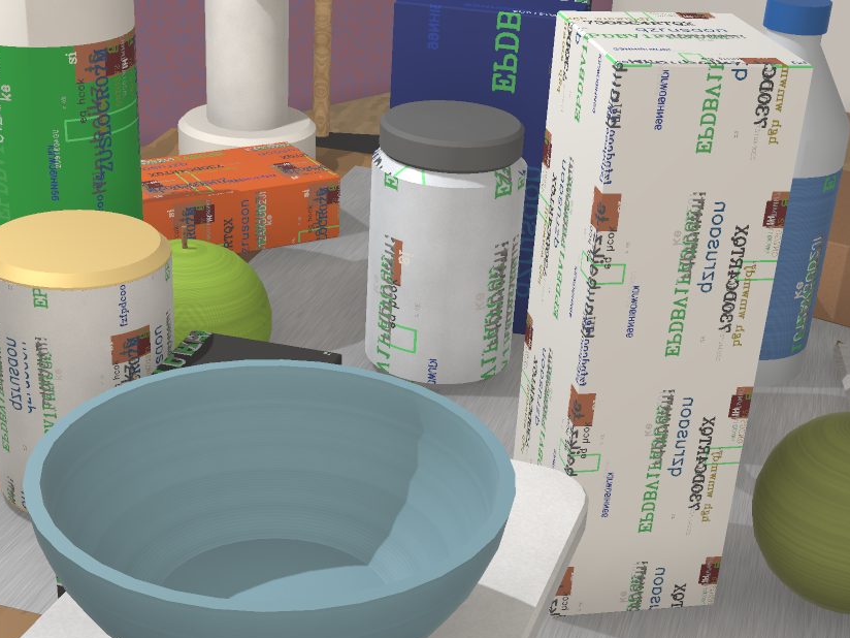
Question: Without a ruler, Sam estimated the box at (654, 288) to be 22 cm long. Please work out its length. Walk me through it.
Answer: Distance from the camera ~ 52.9 cm
Opposite edges: (628, 610), (687, 12)
Size in the image = sqrt((687 - 628)**2 + (610 - 12)**2) = 601 px
Focal length ~ 1440 px
Physical size = distance from the camera * size in the image / focal length = 52.9 * 601 / 1440 = 22.1 cm
